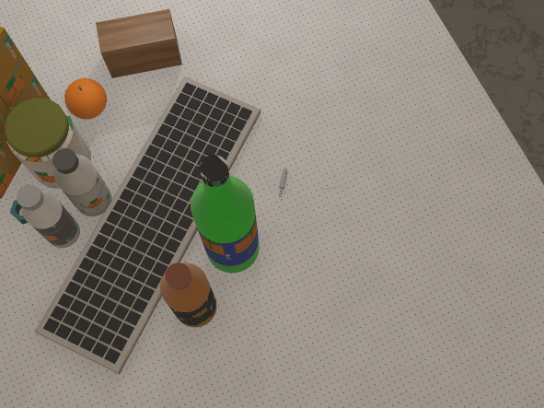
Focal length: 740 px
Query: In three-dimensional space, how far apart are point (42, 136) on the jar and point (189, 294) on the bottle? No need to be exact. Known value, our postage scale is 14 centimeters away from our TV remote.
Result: 30 centimeters
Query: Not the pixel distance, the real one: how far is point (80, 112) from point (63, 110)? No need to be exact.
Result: 8 centimeters
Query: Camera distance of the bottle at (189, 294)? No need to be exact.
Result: 89 centimeters
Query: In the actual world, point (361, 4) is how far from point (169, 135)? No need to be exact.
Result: 38 centimeters
